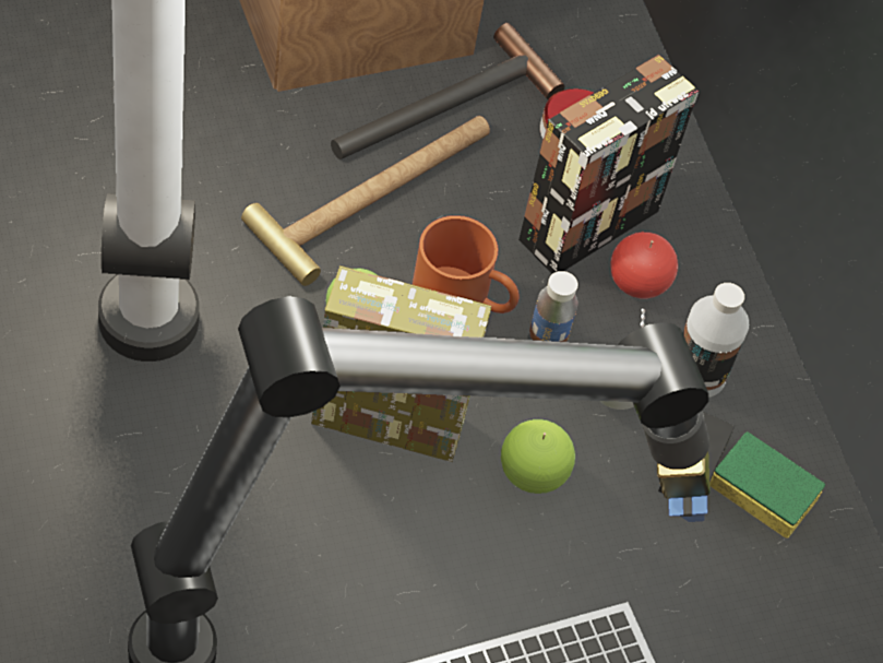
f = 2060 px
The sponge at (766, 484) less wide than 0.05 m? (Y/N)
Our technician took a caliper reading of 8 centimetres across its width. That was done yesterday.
N
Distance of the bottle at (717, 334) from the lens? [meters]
approximately 1.73 m
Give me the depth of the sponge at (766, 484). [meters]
approximately 1.73 m
